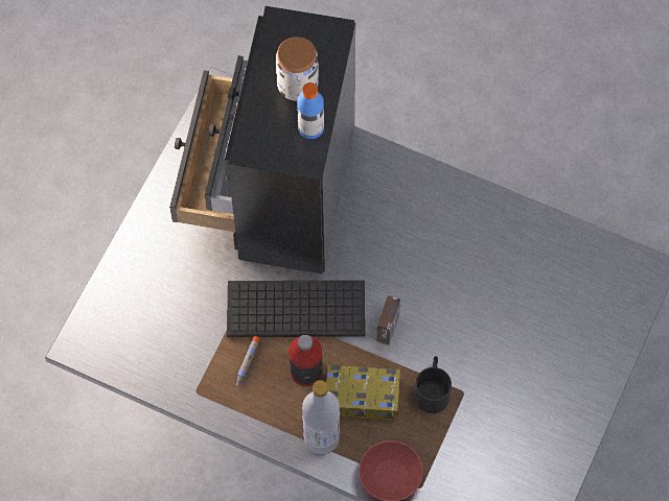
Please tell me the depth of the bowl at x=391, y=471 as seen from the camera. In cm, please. roughly 426 cm
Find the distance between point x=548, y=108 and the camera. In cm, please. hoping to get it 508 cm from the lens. roughly 544 cm
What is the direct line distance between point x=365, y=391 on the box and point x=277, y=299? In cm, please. roughly 30 cm
